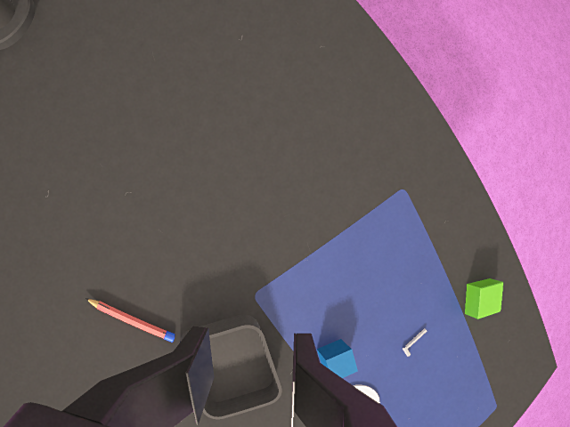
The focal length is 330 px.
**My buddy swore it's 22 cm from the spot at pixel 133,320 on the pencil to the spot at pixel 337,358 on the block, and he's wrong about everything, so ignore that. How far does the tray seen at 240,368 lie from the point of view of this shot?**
39 cm.

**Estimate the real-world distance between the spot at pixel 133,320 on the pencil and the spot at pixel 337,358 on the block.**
25.2 cm.

